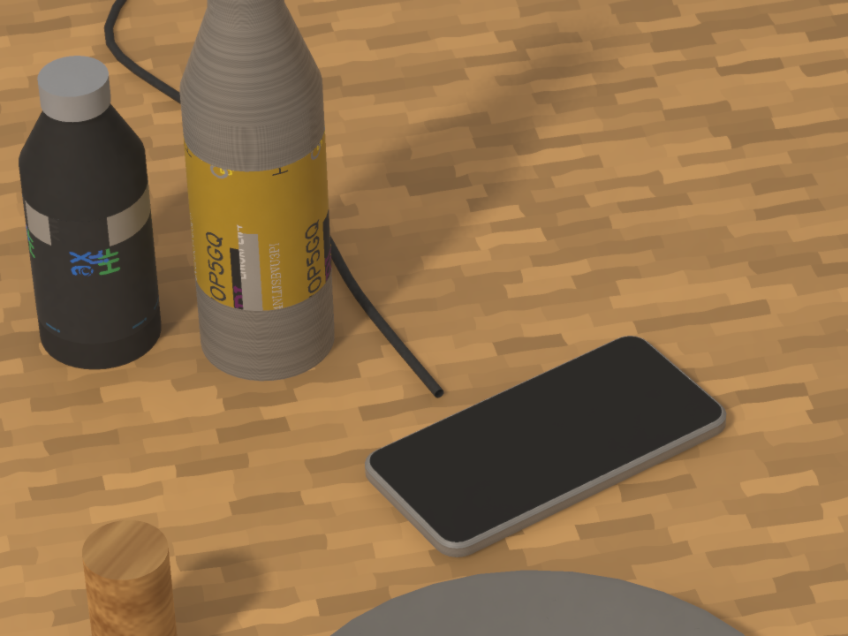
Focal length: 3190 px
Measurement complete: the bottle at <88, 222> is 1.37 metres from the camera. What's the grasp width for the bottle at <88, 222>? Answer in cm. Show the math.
Distance from the camera ≈ 137.0 cm, as given
Edge pixels: (24, 218), (149, 206)
Apparent span = √((149 − 24)² + (218 − 206)²) = 126 px
Actual span = distance from the camera × apparent span / focal length = 137.0 × 126 / 3190 = 5.4 cm
